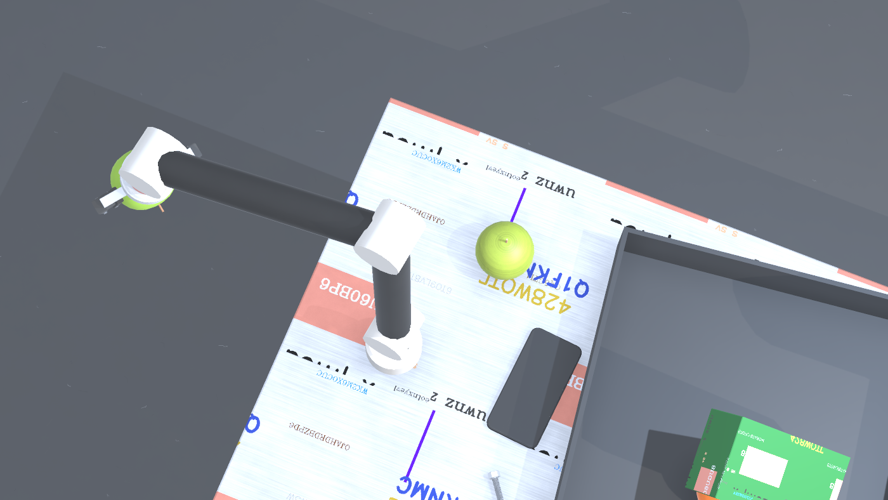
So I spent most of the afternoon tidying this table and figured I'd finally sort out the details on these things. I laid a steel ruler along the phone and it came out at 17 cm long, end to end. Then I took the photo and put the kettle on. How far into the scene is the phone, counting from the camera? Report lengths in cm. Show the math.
True size = 17.0 cm (given)
Edges: (509, 438), (559, 337)
Apparent size = √((559 − 509)² + (438 − 337)²) = 113 px
Focal length ≈ 1840 px
Distance = focal length × true size / apparent size = 1840 × 17.0 / 113 = 276.8 cm
